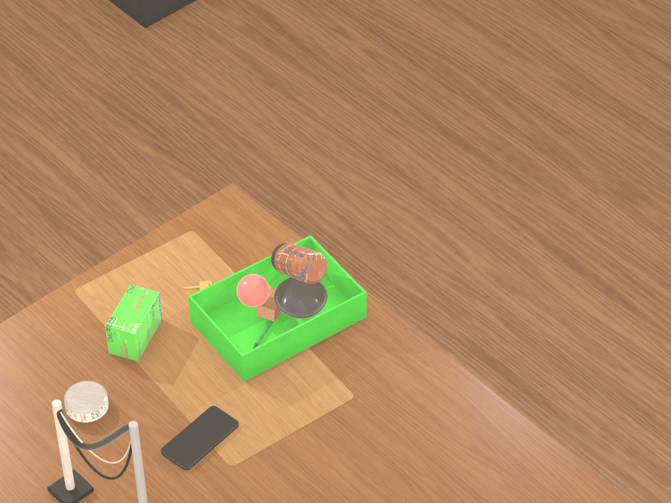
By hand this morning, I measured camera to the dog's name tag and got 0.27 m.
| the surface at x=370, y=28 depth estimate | 5.94 m. |
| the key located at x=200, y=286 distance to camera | 4.33 m. |
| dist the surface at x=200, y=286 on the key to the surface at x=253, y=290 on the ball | 0.18 m. |
